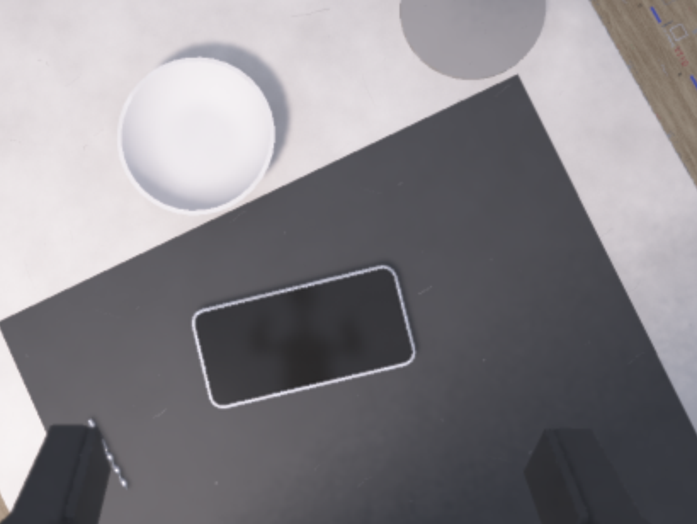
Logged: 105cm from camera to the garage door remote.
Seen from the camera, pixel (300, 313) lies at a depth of 42.4cm.
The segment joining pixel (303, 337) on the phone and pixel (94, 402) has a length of 16cm.
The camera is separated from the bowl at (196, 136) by 42.9cm.
